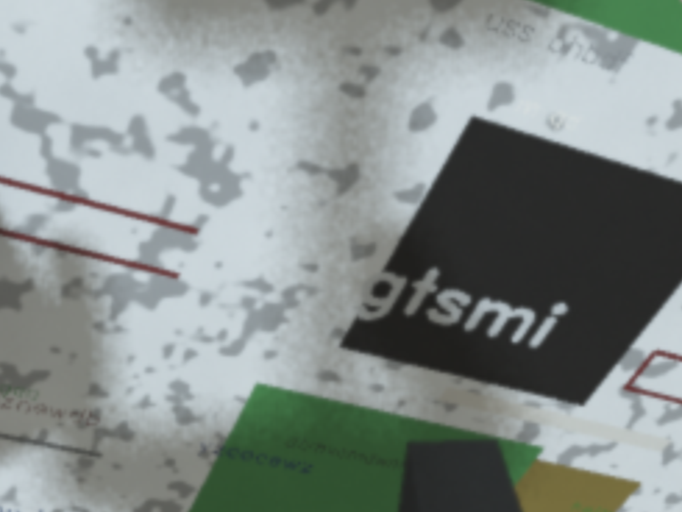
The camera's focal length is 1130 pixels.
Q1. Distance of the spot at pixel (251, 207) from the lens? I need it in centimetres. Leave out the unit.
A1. 23.2

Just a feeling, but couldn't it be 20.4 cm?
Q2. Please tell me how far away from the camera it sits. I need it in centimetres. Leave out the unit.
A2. 23.2

